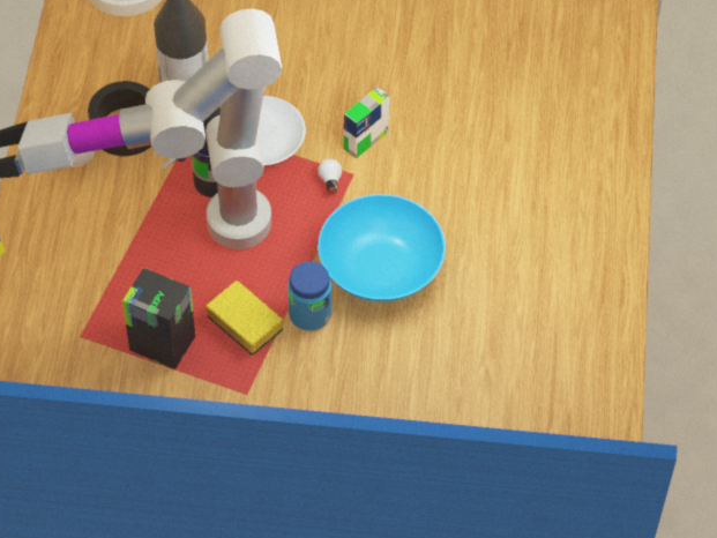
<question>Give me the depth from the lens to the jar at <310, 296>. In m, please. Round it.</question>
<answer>Approx. 3 meters.</answer>
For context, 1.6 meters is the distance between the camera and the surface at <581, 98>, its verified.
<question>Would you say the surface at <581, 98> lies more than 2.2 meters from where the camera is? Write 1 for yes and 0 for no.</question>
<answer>0</answer>
